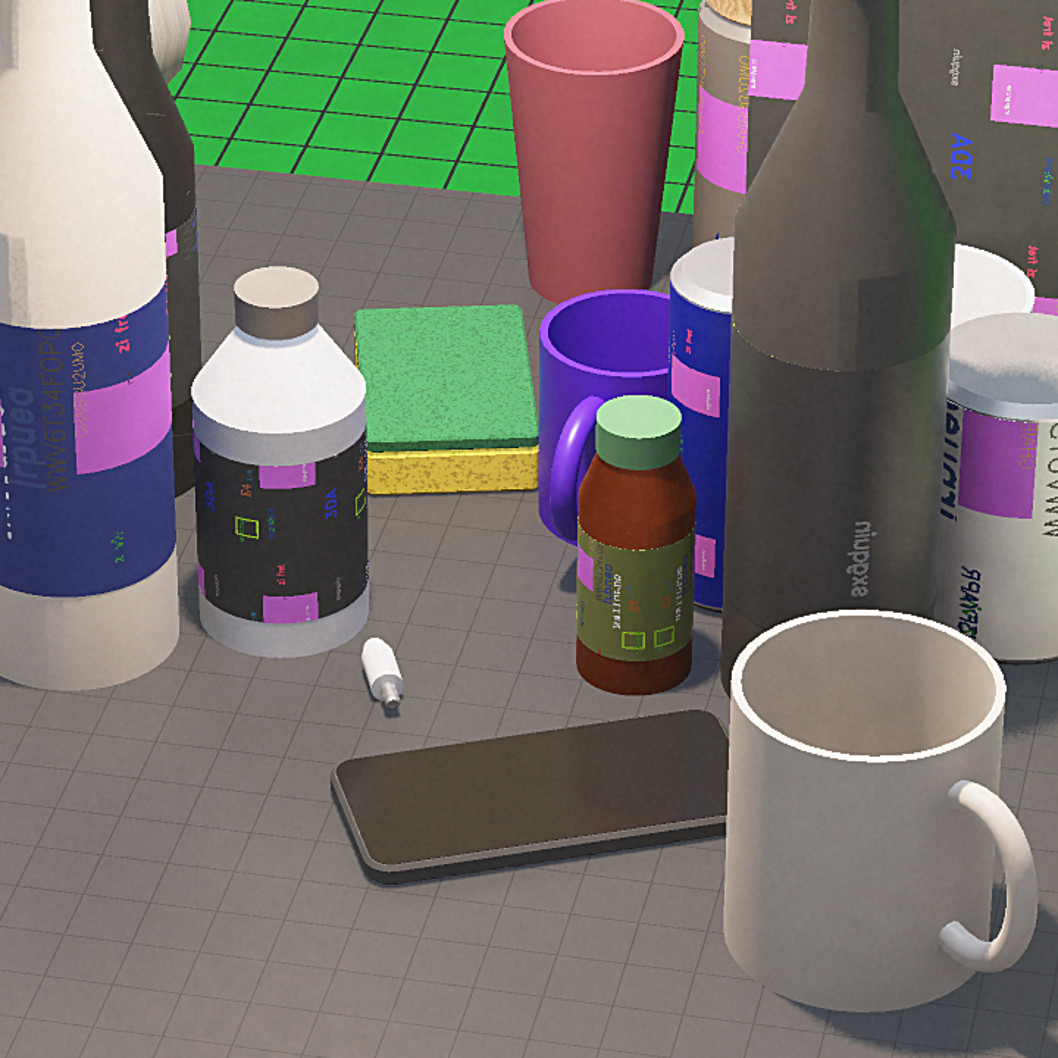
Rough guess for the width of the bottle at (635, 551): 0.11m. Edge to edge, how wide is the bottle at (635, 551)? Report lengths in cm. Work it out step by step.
Depth ~ 177.6 cm
Endpoints: (578, 544), (695, 546)
Apparent size = sqrt((695 - 578)**2 + (546 - 544)**2) = 117 px
Focal length ~ 5000 px
Real size = depth * apparent size / focal length = 177.6 * 117 / 5000 = 4.2 cm
